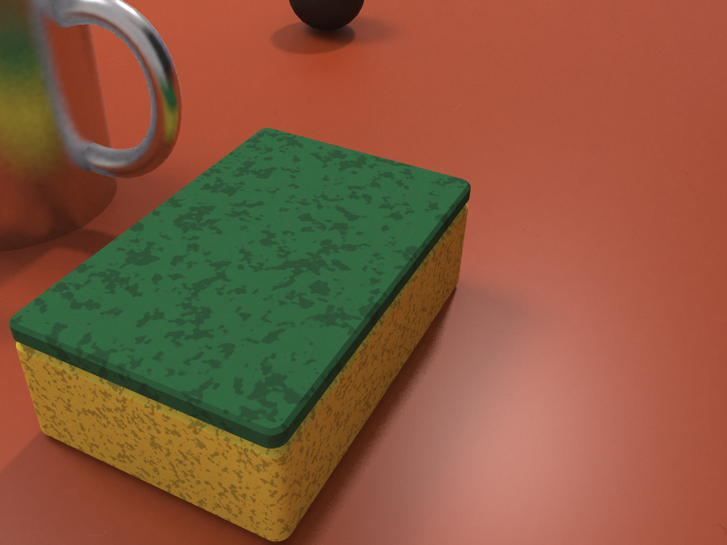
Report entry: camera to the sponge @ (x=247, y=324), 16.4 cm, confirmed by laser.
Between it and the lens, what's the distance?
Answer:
16.4 cm
